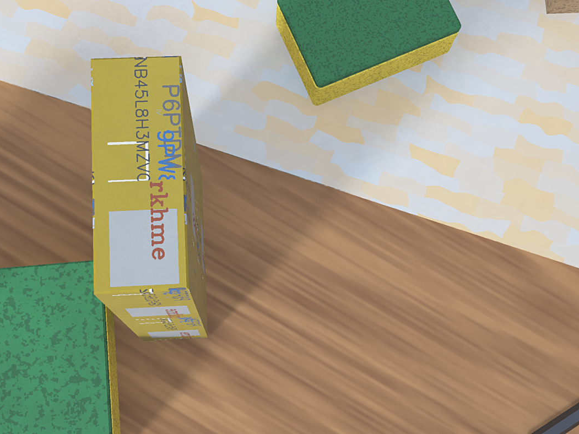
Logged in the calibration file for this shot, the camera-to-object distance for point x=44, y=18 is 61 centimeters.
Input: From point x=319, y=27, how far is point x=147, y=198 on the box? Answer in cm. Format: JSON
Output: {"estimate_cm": 21.5}
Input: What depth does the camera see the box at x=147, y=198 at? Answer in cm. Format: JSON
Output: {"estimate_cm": 39.8}
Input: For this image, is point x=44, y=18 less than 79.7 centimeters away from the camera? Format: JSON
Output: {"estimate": true}
